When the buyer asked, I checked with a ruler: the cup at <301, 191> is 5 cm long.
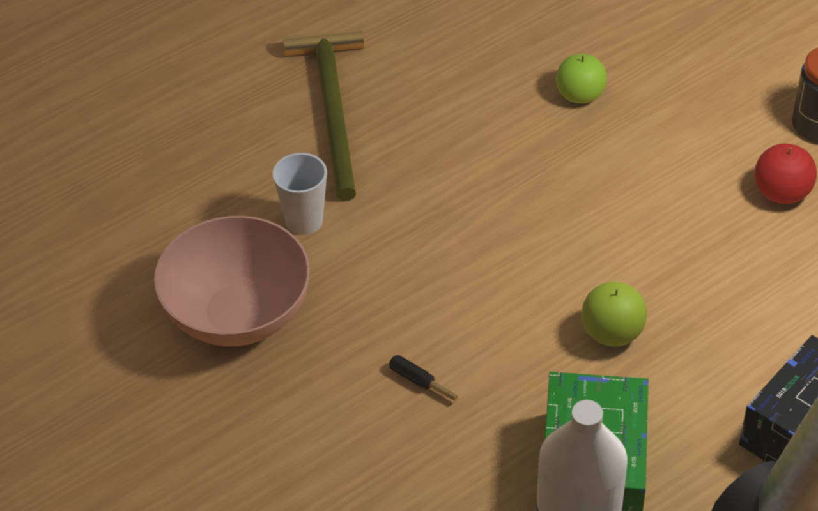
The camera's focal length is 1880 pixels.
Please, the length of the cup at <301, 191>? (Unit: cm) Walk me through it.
Actual size = 5.0 cm (your figure)
So the length is 5.0 cm.
